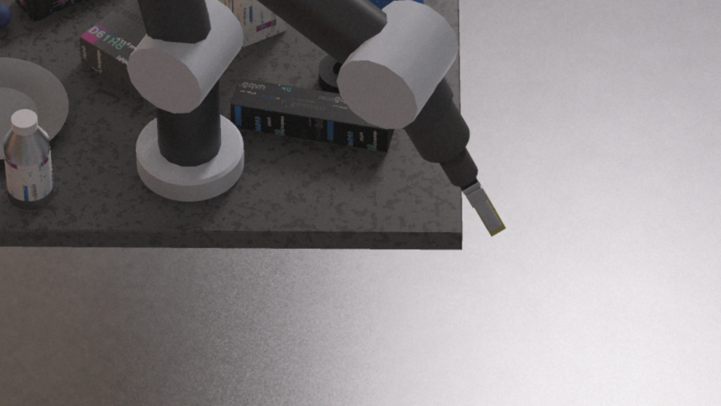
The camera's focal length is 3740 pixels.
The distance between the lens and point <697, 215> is 541 centimeters.
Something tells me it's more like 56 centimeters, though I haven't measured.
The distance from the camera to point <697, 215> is 541 centimeters.
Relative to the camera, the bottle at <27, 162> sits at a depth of 430 centimeters.
